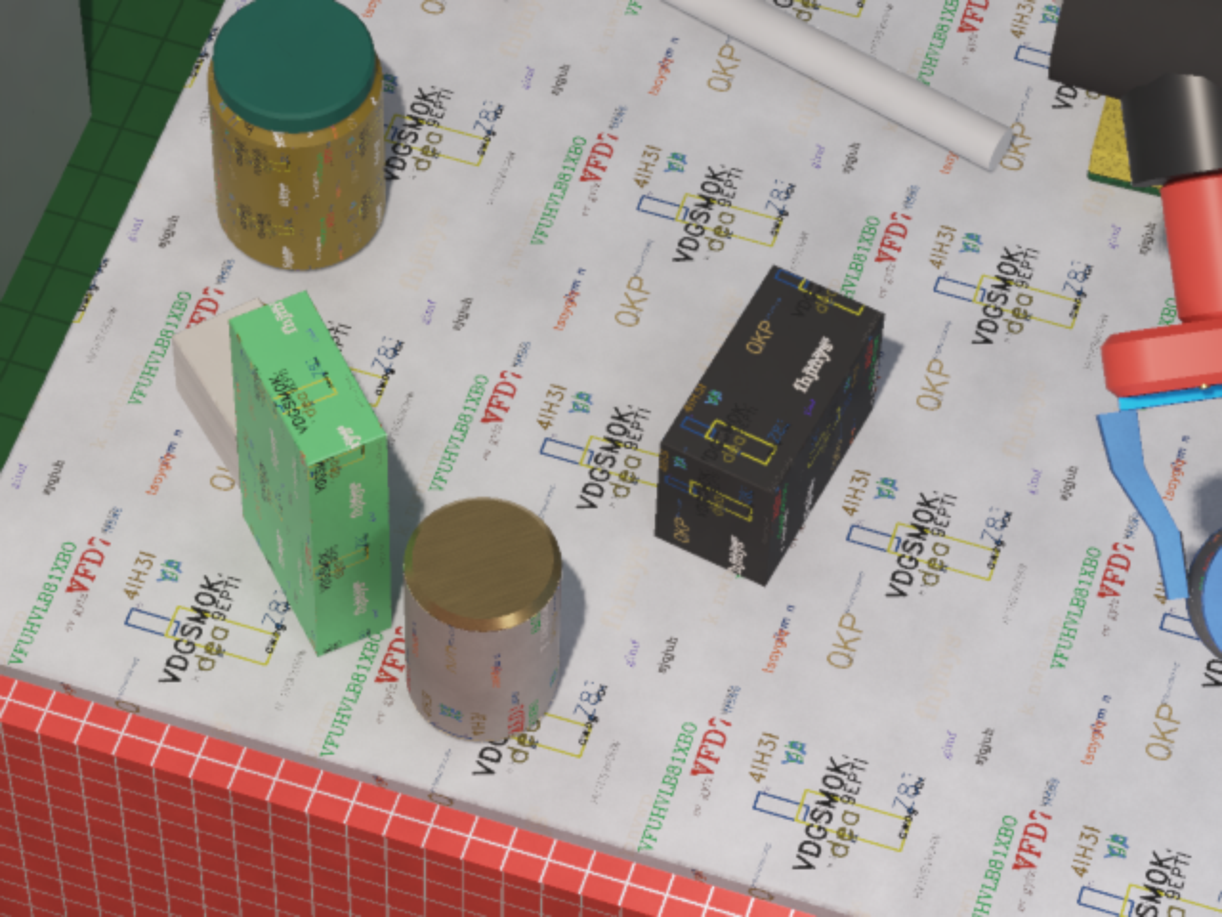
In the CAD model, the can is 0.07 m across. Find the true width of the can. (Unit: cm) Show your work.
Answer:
Real span = 7.0 cm, as given
No estimate is needed, so the answer is 7.0 cm.
